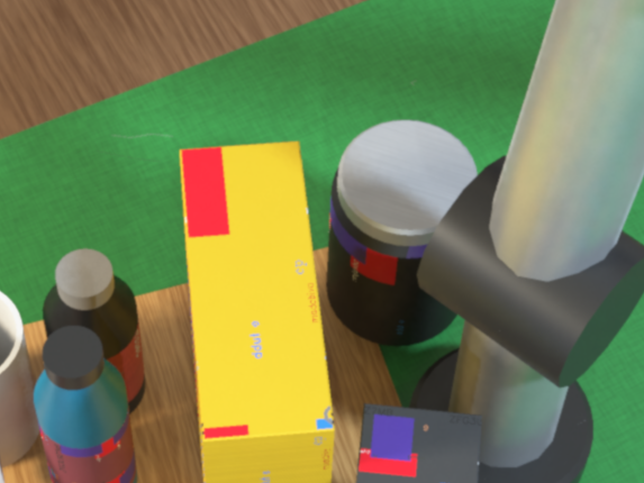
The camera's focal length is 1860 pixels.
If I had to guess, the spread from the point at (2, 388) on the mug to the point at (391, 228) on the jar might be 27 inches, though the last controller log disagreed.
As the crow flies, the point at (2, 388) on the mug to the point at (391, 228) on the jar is 9 inches.
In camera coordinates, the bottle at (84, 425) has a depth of 37 inches.
